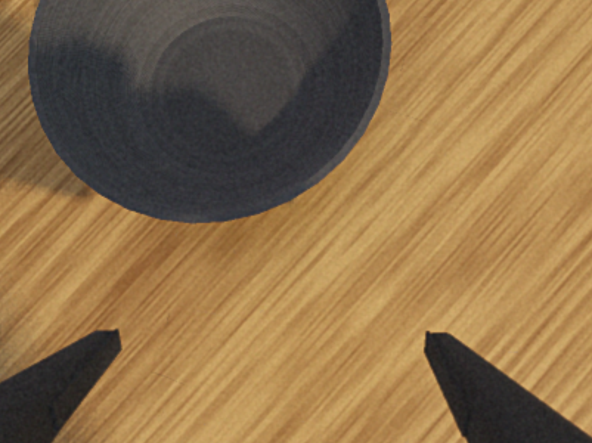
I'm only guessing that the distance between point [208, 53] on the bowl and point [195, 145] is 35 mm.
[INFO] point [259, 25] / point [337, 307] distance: 129 mm.
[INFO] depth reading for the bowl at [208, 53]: 193 mm.
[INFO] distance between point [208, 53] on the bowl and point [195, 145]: 43 mm.
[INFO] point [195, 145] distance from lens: 186 mm.
